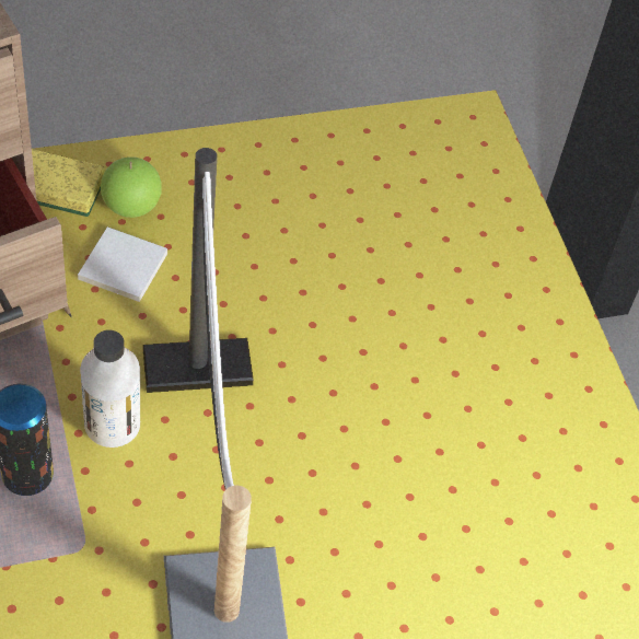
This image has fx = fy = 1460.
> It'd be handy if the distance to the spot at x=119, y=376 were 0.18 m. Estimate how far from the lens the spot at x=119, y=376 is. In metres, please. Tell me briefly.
1.43 m or so.
